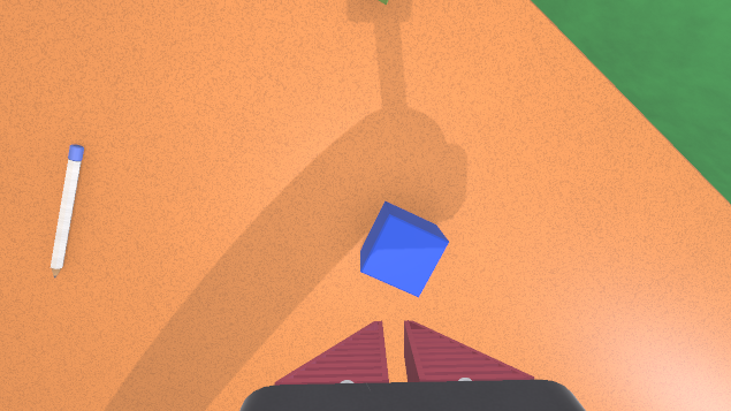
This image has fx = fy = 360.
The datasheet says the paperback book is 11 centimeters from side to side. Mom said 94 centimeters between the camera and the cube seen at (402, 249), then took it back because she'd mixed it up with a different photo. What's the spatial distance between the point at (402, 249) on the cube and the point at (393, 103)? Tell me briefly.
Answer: Looks like 11.8 centimeters.
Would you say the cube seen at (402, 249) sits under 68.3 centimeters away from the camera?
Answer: Yes
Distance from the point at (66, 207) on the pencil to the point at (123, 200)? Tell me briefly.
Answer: roughly 4.4 centimeters
